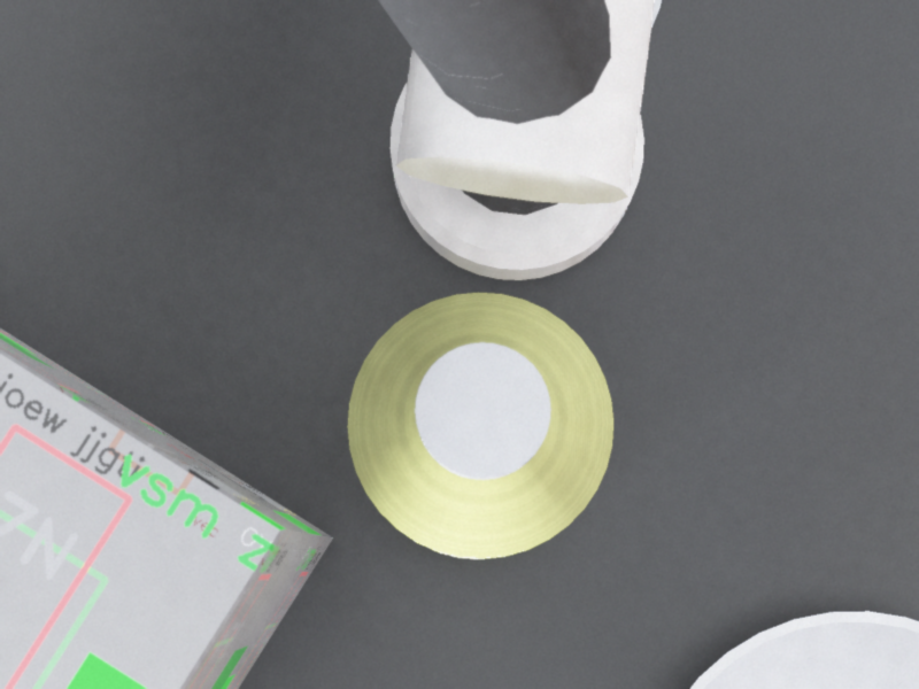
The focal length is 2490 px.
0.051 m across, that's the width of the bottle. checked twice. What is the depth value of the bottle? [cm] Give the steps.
Actual size = 5.1 cm (given)
Edge pixels: (362, 484), (598, 366)
Apparent size = sqrt((598 - 362)**2 + (484 - 366)**2) = 264 px
Depth = focal length * actual size / apparent size = 2490 * 5.1 / 264 = 48.1 cm
